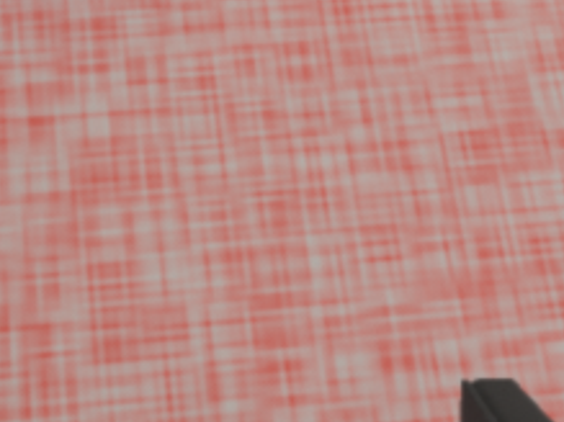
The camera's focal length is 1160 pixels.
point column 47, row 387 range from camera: 24.2 cm
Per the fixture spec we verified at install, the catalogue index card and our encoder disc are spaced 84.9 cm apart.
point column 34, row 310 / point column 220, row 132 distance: 5.7 cm
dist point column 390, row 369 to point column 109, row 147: 7.7 cm
